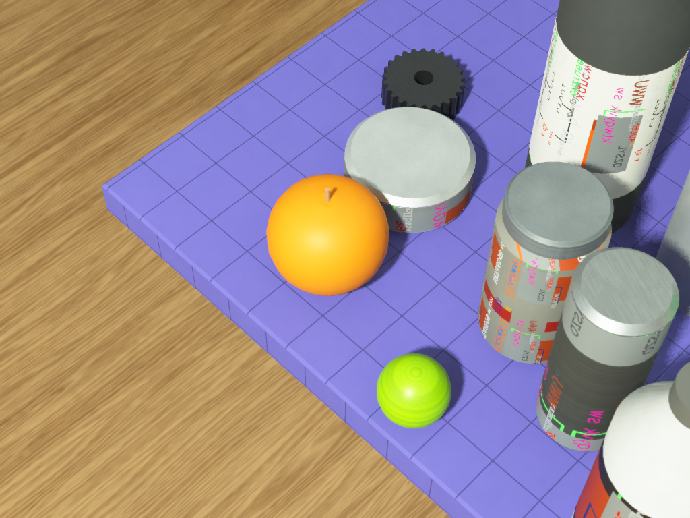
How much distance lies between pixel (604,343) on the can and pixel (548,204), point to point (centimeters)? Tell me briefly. That's roughly 9 centimeters.
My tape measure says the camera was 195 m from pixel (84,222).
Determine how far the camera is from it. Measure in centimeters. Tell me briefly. That 195 m doesn't fit this picture. I'd estimate 195 centimeters.
